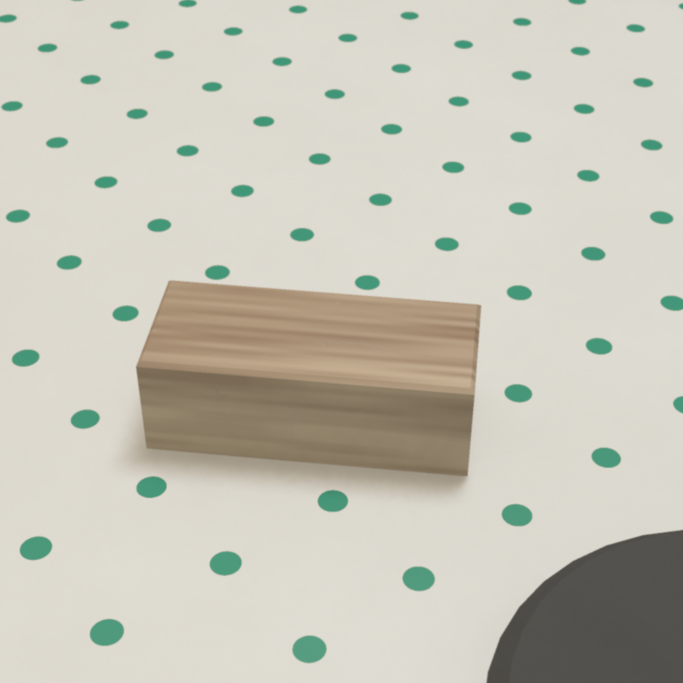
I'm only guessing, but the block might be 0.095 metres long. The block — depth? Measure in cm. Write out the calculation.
True size: about 8.9 cm
Edges: (138, 362), (474, 390)
Size in pixels = sqrt((474 - 138)^2 + (390 - 362)^2) = 337 px
Focal length: about 1320 px
Depth = focal length * true size / size in pixels = 1320 * 8.9 / 337 = 34.9 cm
